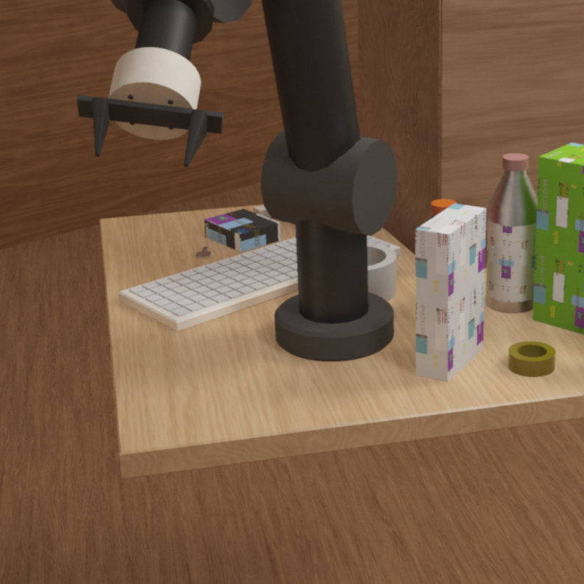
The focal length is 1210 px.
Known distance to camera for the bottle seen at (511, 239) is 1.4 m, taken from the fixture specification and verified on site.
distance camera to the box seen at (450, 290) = 1.2 m.
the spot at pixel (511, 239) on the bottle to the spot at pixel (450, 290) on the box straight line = 0.2 m.
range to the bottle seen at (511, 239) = 1.4 m.
